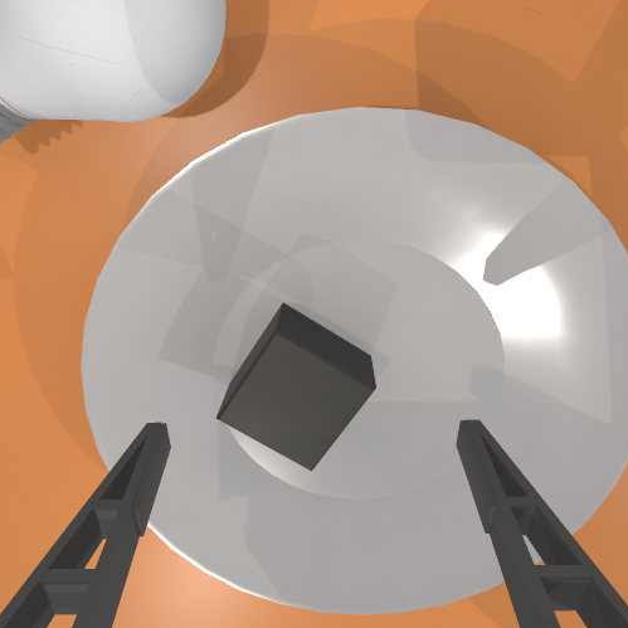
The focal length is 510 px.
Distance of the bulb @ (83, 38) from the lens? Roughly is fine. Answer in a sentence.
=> The camera depth at the bulb @ (83, 38) is 10 centimetres.
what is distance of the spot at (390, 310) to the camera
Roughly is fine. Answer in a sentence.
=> The distance between the lens and the spot at (390, 310) is 17 centimetres.
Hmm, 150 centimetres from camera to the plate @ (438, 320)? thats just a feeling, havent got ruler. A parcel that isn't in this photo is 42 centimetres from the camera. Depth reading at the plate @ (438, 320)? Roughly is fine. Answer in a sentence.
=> The z-distance from the camera to the plate @ (438, 320) is 17 centimetres.
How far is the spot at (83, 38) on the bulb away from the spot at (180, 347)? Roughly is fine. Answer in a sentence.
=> The segment joining the spot at (83, 38) on the bulb and the spot at (180, 347) has a length of 10 centimetres.
